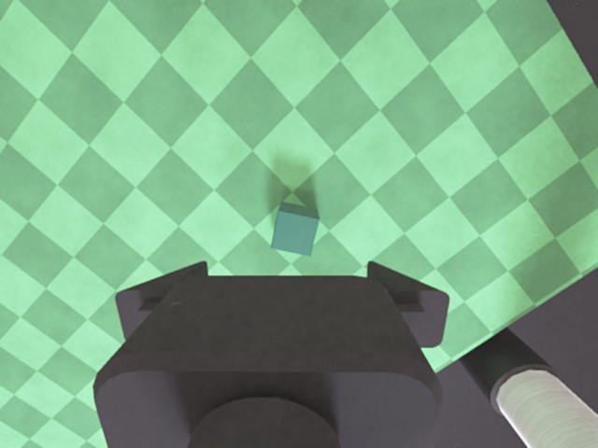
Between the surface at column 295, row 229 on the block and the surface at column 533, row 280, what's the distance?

That's roughly 0.293 metres.

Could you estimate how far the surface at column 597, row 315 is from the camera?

1.15 metres or so.

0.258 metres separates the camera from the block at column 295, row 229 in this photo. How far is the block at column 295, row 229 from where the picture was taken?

It's 0.258 metres away.

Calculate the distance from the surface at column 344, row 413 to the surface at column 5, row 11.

I get 0.412 metres.

